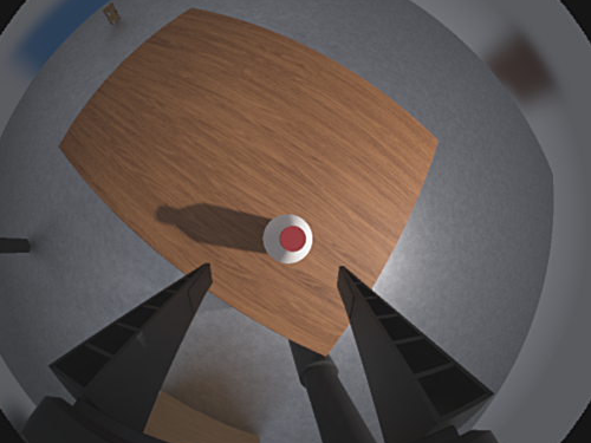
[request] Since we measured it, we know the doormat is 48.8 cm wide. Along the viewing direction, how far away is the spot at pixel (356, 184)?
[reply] About 45.6 cm
